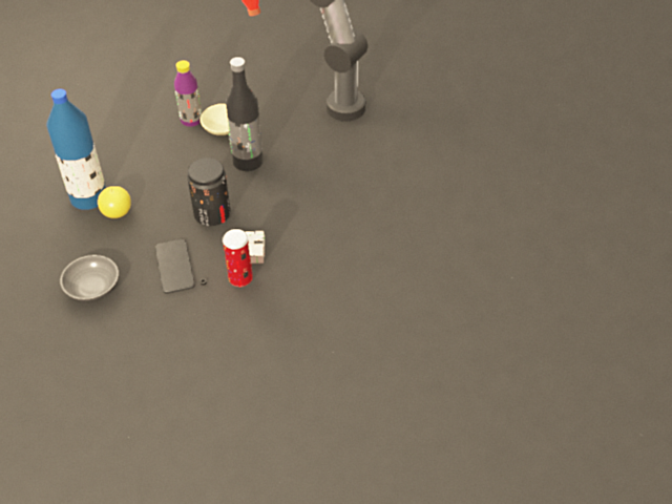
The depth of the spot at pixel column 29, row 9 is 9 feet.
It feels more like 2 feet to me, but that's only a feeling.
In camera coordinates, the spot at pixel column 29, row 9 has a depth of 9 feet.
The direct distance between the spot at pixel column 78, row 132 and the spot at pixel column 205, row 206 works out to 1 foot.
